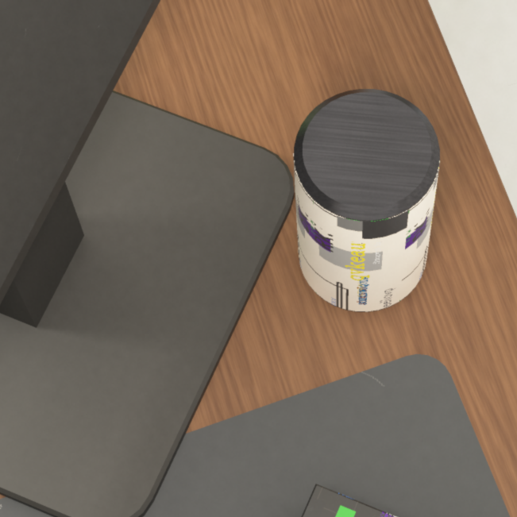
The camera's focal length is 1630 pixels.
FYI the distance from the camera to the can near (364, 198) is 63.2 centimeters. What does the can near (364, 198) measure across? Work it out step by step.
Depth = 63.2 cm (your figure)
Edges: (295, 200), (434, 200)
Span in the image = 434 − 295 = 139 px
Physical span = depth × span in the image ÷ focal length = 63.2 × 139 ÷ 1630 = 5.4 cm
